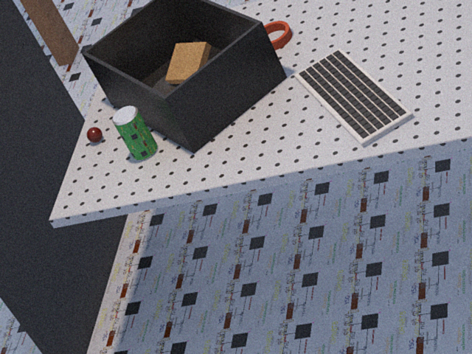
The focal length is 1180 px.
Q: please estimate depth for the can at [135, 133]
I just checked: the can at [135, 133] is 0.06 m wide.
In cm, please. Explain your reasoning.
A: Actual size = 6.0 cm (your figure)
Opposite edges: (123, 139), (147, 126)
Size in the image = √((147 - 123)² + (139 - 126)²) = 27 px
Depth = focal length · actual size / size in the image = 1180 · 6.0 / 27 = 262.2 cm
